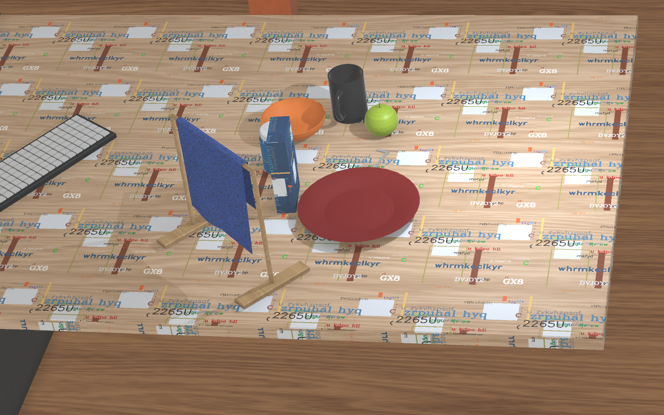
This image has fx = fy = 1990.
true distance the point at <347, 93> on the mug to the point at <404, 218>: 1.3 feet
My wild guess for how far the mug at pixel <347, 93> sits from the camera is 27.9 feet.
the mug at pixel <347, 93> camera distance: 13.7 feet
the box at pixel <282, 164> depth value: 12.8 feet
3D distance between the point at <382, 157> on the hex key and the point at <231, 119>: 1.2 feet
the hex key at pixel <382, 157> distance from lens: 13.4 feet
